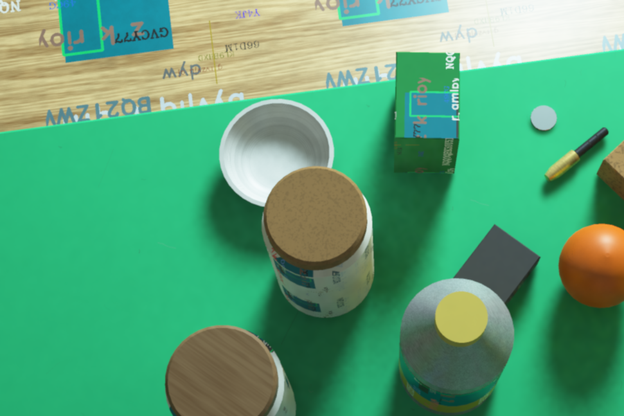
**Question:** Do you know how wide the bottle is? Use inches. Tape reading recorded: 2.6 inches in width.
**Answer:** 2.6

